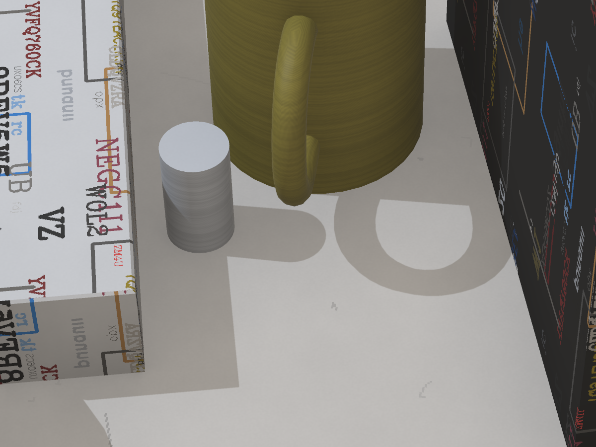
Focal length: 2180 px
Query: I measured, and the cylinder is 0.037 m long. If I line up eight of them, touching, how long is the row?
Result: Going by the figure you gave, it's 0.296 m.
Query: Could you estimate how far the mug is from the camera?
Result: The camera is 0.581 m from the mug.
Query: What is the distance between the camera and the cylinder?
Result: The camera is 0.58 m from the cylinder.
